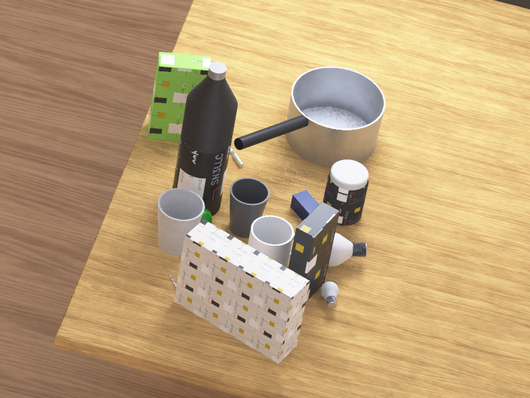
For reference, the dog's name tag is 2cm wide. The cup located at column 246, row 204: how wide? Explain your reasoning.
Distance ~ 516.0 cm
Edge pixels: (230, 207), (264, 207)
Span in pixels = 264 - 230 = 34 px
Focal length ~ 3010 px
Real span = distance * span in pixels / focal length = 516.0 * 34 / 3010 = 5.8 cm
